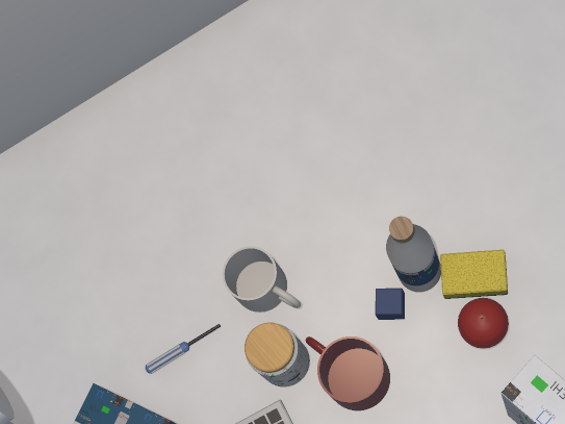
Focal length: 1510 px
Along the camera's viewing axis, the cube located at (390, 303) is 203 cm out.
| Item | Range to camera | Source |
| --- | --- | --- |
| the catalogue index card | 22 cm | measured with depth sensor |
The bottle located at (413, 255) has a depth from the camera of 191 cm.
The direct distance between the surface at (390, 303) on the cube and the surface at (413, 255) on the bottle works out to 14 cm.
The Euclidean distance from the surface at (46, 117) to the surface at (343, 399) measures 60 cm.
